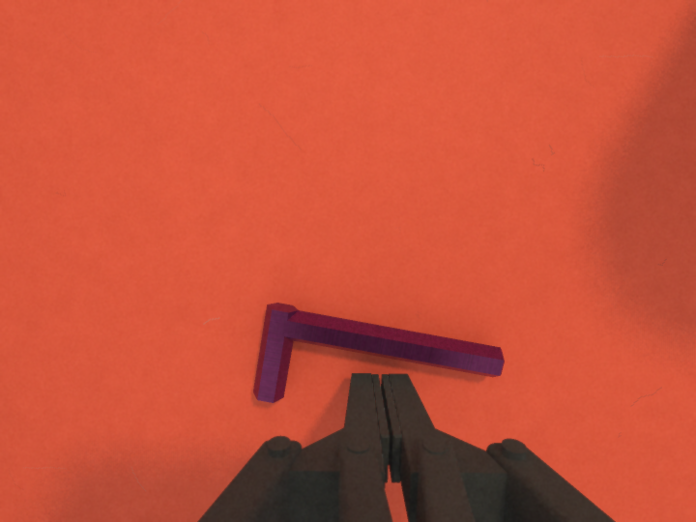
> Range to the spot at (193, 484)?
12.2 centimetres
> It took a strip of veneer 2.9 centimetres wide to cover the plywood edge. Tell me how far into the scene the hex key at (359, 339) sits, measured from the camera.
10.7 centimetres
